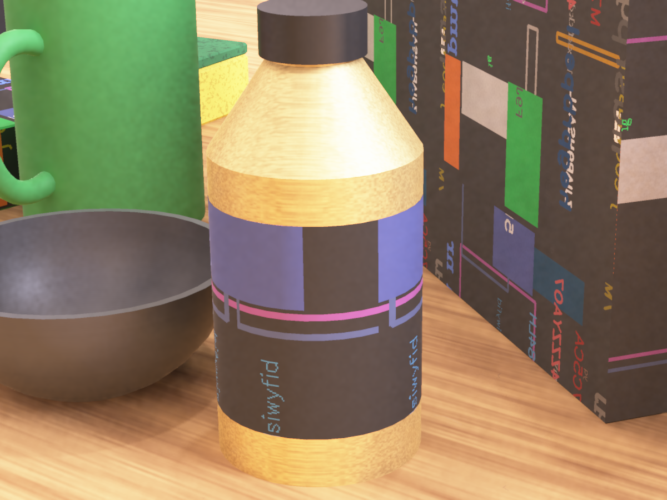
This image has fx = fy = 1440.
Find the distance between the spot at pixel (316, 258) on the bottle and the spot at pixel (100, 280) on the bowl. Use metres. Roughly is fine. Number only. 0.15
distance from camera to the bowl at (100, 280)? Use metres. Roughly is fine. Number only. 0.51
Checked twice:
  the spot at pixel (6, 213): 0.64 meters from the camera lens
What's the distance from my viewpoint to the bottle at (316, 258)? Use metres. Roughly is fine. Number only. 0.38
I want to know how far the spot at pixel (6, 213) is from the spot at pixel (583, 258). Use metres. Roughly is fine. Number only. 0.3
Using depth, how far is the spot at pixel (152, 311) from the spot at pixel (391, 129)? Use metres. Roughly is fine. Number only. 0.09
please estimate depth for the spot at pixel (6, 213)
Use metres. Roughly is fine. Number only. 0.64
